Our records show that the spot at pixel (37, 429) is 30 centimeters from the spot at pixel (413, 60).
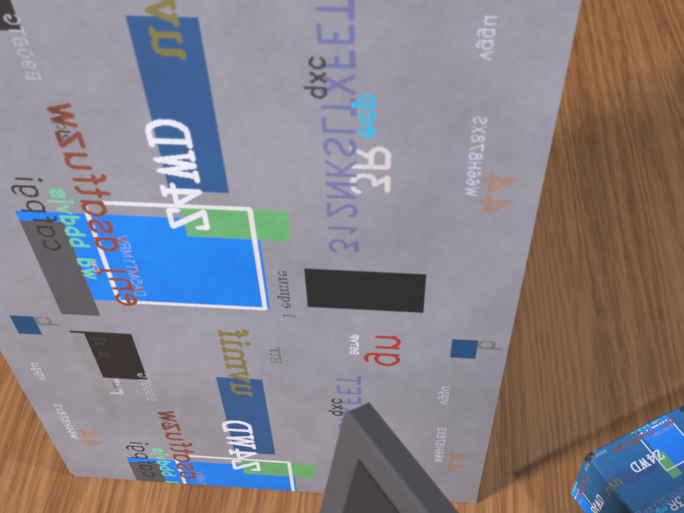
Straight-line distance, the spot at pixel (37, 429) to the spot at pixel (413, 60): 30 centimeters.
